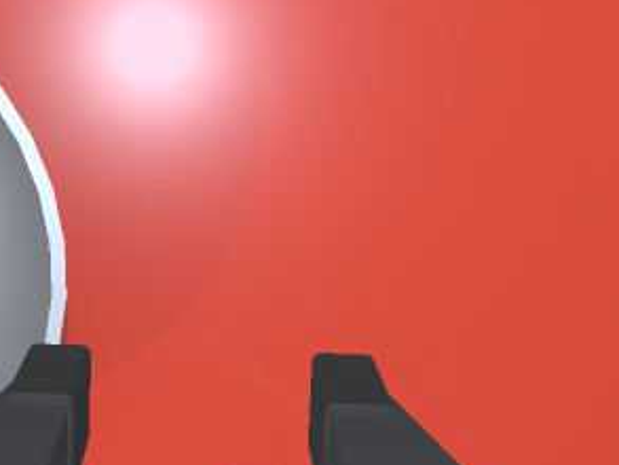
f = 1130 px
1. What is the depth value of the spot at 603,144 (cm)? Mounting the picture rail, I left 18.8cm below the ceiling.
The spot at 603,144 sits 25.6cm from the camera.
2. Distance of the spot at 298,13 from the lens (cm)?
The depth of the spot at 298,13 is 24.6cm.
